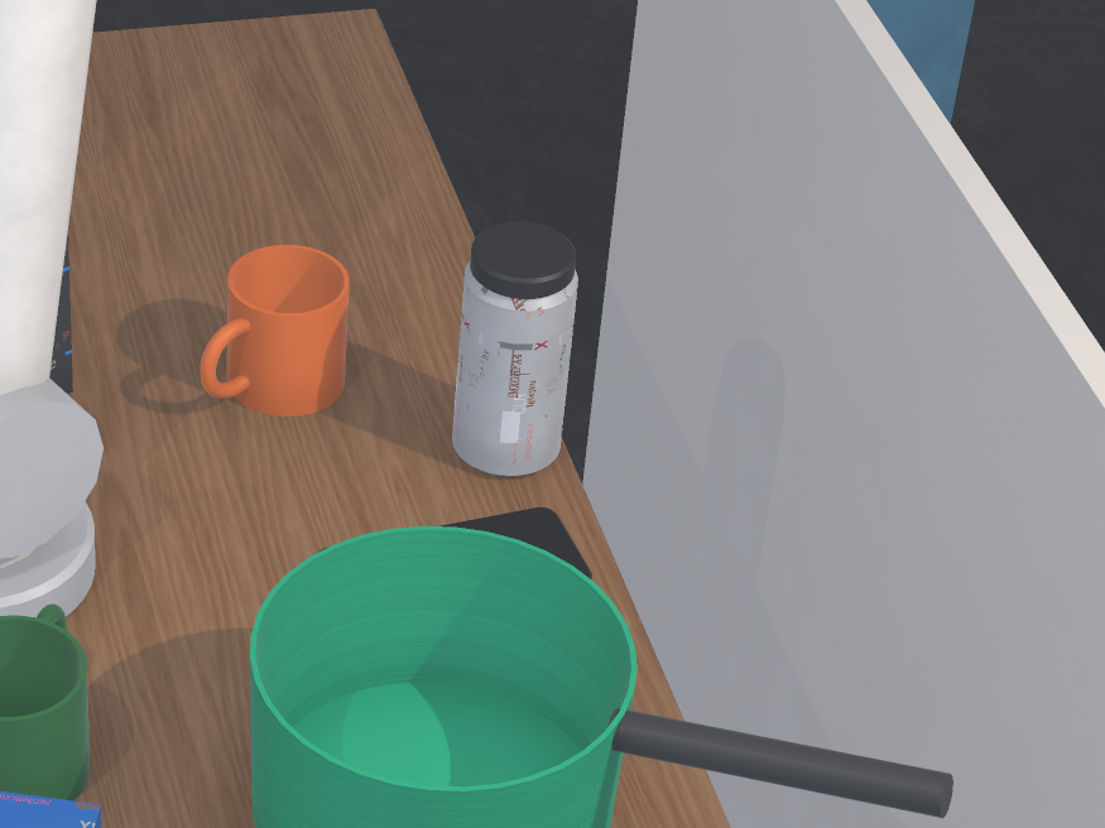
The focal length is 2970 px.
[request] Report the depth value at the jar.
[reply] ~1.75m
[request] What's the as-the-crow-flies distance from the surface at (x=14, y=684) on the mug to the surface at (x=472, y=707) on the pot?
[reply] ~0.26m
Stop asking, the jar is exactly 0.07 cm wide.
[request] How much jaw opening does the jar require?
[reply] Roughly 0.07m. The 0.07 cm figure must have the wrong number or unit.
